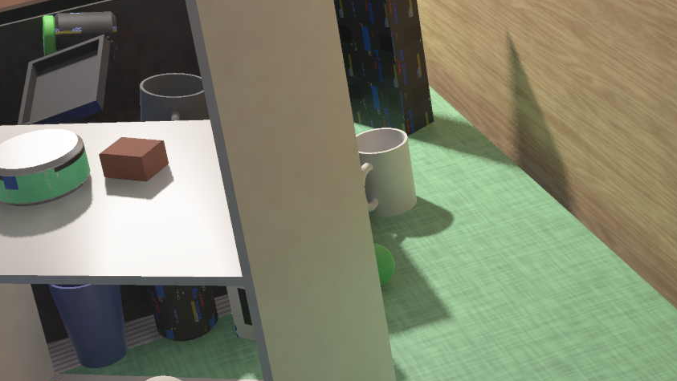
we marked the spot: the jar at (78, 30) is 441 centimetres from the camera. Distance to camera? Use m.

4.41 meters

